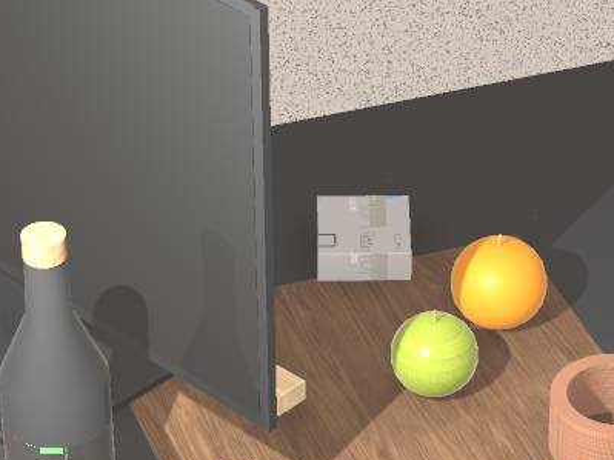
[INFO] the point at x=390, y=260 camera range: 2.52 metres
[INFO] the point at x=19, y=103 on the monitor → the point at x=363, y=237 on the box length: 0.37 metres
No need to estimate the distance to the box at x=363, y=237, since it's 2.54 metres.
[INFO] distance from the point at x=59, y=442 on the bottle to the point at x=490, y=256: 0.47 metres
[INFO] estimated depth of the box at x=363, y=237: 2.54 metres
